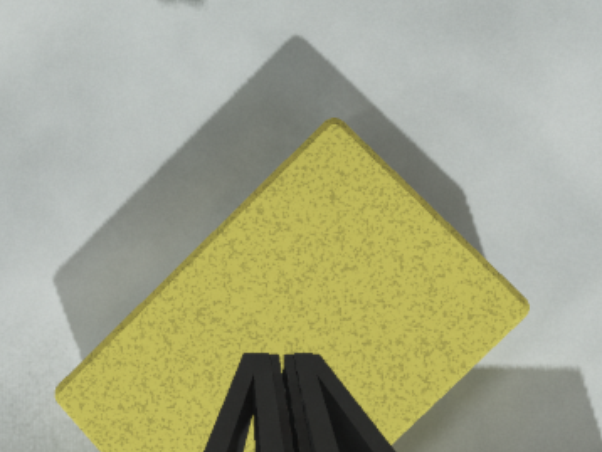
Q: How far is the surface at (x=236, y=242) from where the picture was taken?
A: 0.161 meters.
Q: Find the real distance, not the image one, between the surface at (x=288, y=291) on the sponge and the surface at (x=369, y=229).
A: 0.027 meters.
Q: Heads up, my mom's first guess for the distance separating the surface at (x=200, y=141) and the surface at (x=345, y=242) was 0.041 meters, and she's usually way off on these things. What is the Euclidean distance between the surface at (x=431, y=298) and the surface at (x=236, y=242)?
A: 0.053 meters.
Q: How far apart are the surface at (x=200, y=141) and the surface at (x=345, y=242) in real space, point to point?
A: 0.06 meters.
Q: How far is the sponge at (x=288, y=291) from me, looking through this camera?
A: 0.161 meters.
